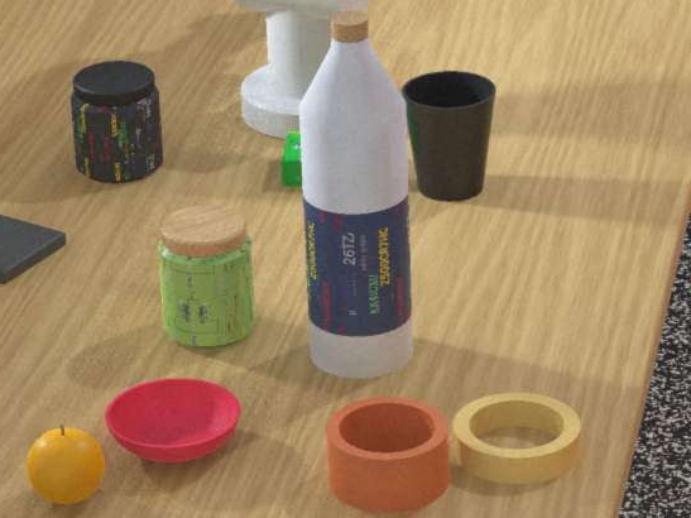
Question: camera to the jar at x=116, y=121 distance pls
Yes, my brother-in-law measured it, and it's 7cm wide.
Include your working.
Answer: Real size ~ 7.0 cm (as stated)
Edges: (73, 125), (159, 119)
Apparent size = sqrt((159 - 73)**2 + (125 - 119)**2) = 86 px
Focal length ~ 2840 px
Distance from the camera = focal length * real size / apparent size = 2840 * 7.0 / 86 = 231.2 cm
